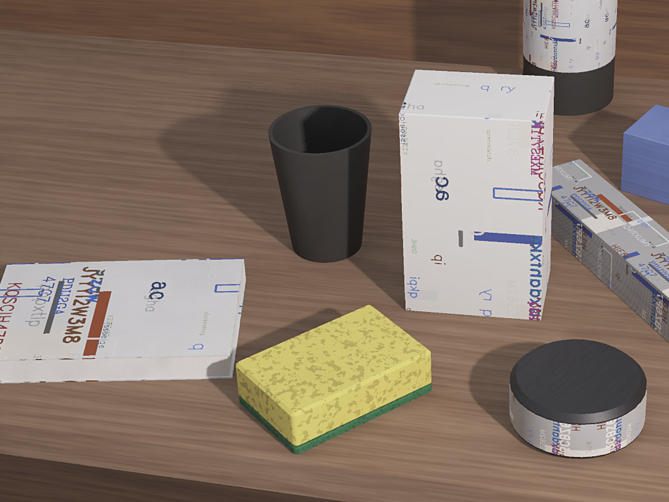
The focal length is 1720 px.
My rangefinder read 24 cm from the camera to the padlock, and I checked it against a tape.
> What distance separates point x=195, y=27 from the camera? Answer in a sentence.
Point x=195, y=27 sits 173.9 cm from the camera.
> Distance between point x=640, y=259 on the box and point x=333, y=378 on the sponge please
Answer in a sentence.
The segment joining point x=640, y=259 on the box and point x=333, y=378 on the sponge has a length of 24 cm.
